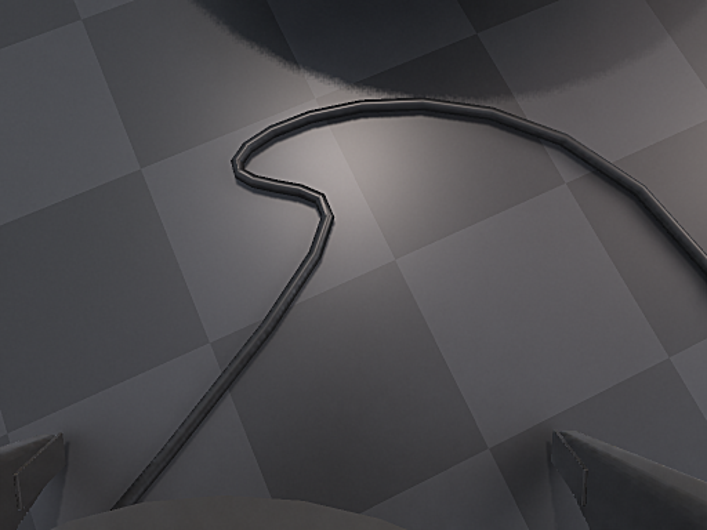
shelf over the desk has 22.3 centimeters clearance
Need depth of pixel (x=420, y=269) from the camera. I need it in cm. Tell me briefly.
12 cm.
